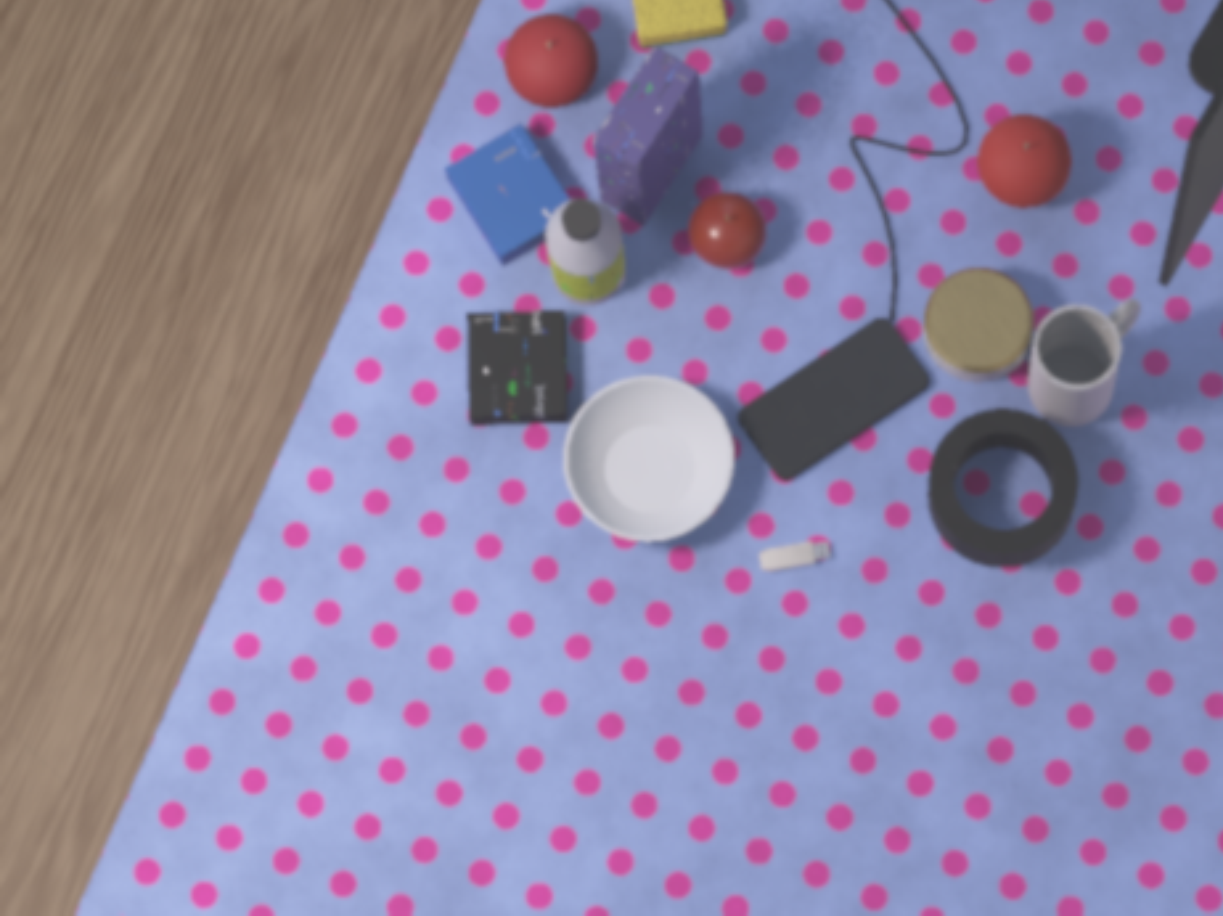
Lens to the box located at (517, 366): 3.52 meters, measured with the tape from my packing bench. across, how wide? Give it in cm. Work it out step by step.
Distance from the camera ≈ 352.0 cm (as stated)
Edge pixels: (470, 369), (565, 366)
Span in the image = sqrt((565 - 470)^2 + (369 - 366)^2) = 95 px
Focal length ≈ 5550 px
Actual span = distance from the camera * span in the image / focal length = 352.0 * 95 / 5550 = 6.0 cm
